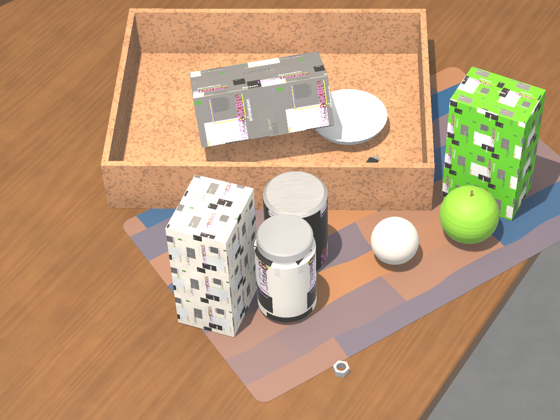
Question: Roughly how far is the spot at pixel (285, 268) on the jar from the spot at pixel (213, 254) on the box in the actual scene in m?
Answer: 0.09

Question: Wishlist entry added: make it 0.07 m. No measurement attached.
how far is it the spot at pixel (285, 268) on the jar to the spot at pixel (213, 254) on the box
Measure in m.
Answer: 0.09

